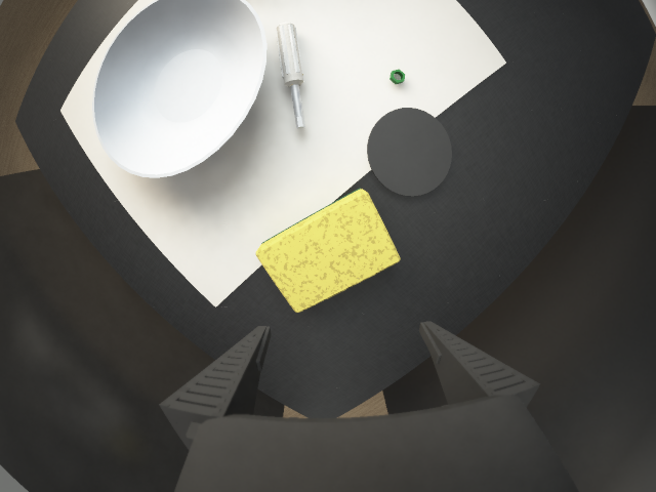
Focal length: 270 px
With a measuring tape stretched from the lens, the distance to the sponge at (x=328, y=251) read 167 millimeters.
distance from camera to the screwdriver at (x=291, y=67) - 138 millimeters
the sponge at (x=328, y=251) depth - 167 millimeters
